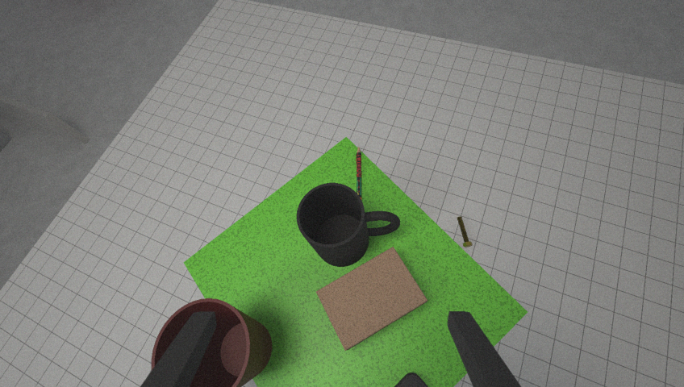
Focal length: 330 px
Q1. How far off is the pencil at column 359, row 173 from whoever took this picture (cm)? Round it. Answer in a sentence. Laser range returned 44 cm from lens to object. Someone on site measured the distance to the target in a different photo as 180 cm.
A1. It's 44 cm, as stated.

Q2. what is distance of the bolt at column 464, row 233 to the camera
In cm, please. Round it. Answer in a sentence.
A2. It's 39 cm away.

